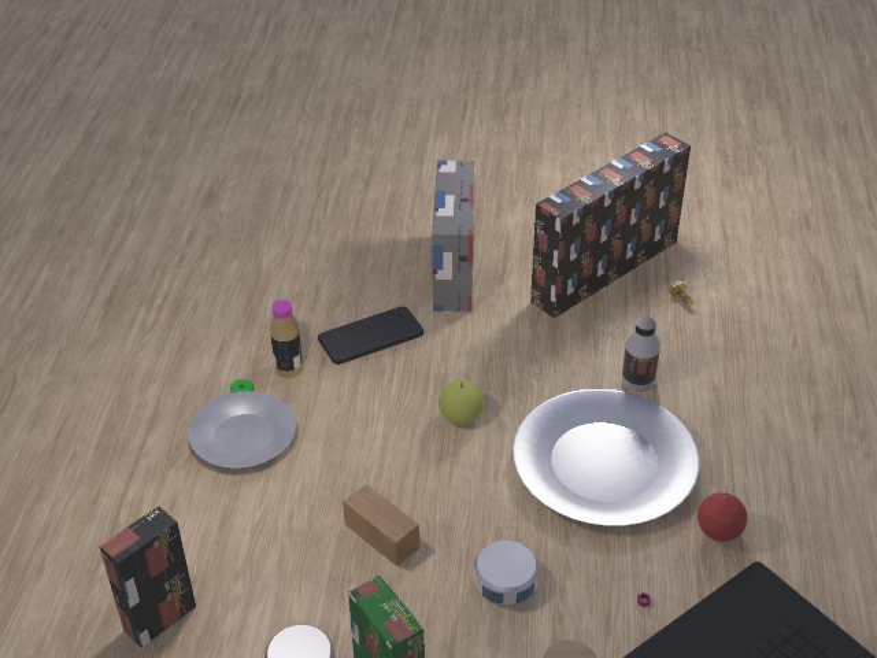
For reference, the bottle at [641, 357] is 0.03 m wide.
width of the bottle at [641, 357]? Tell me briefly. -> 0.03 m
